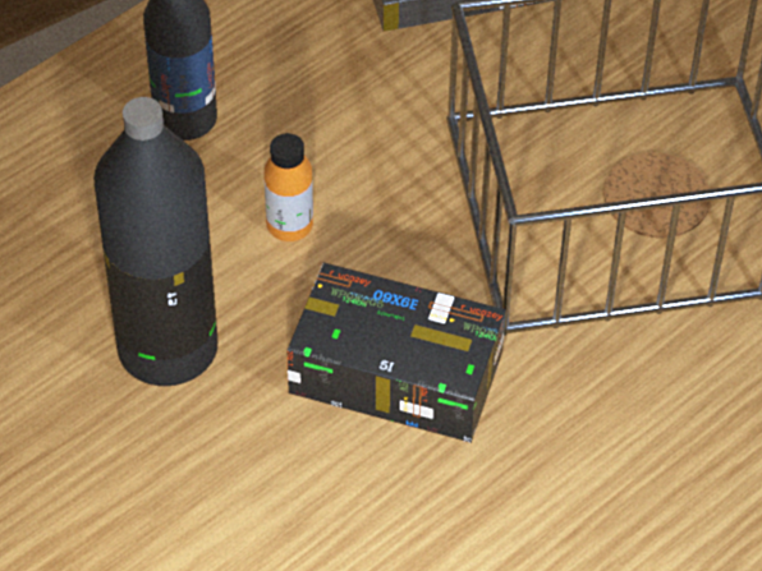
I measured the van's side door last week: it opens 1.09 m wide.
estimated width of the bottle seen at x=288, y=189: 0.04 m
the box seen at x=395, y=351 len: 0.17 m
